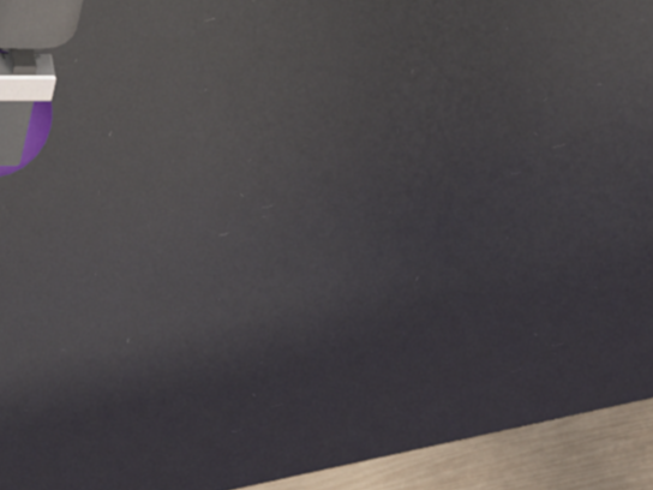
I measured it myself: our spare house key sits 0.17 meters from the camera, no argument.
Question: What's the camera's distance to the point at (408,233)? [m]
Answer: 2.98 meters

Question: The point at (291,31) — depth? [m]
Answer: 2.83 meters

